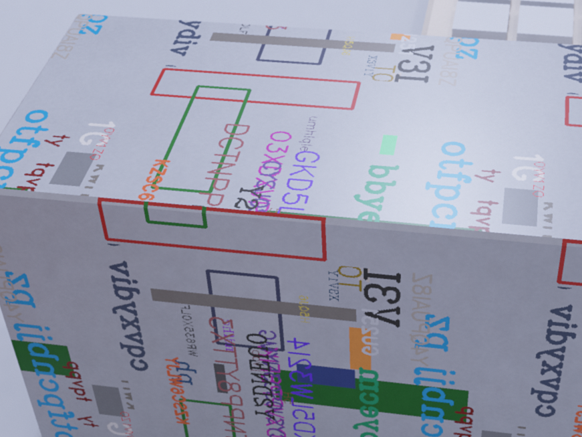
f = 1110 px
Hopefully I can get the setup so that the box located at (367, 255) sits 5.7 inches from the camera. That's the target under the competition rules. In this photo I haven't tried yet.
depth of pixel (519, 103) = 7.9 inches
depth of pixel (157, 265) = 7.6 inches
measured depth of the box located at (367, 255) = 7.1 inches
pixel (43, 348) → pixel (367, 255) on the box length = 2.8 inches
